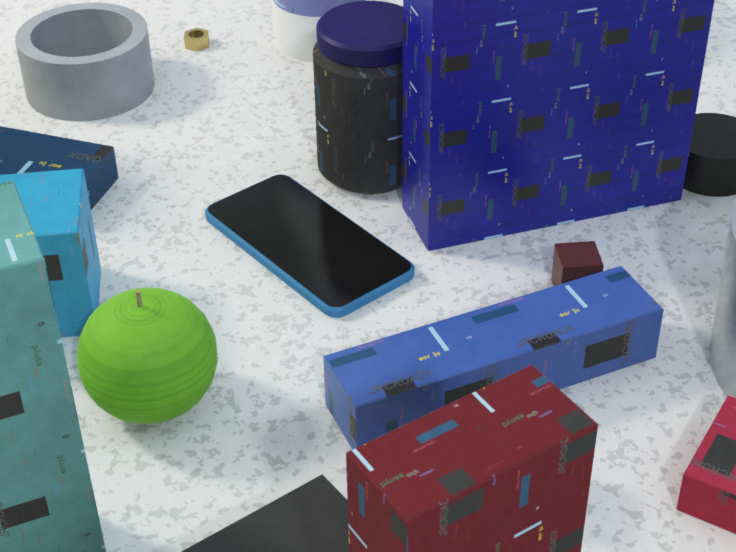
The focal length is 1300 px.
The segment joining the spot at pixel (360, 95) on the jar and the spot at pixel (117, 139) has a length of 0.211 metres.
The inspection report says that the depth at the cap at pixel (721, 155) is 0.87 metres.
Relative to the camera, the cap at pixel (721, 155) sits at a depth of 0.87 metres.
